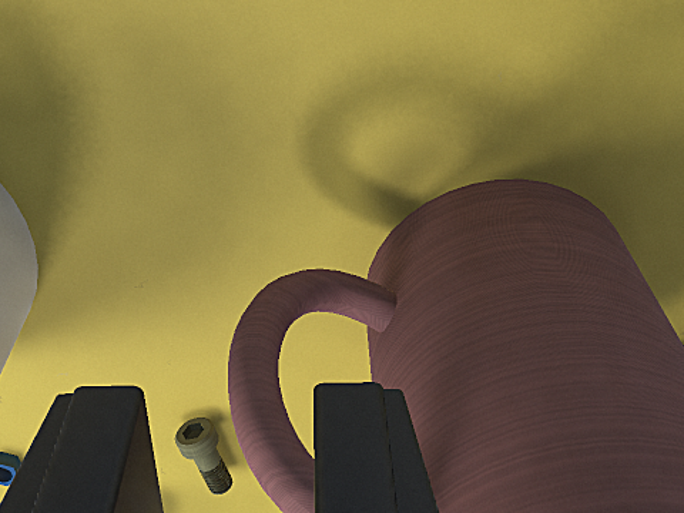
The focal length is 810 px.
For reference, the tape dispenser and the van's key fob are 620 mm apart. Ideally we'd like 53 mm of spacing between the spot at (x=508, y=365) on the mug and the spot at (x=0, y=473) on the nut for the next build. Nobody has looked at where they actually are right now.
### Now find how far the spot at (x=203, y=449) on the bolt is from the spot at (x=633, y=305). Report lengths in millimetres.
132

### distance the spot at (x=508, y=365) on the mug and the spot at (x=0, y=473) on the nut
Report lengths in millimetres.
183

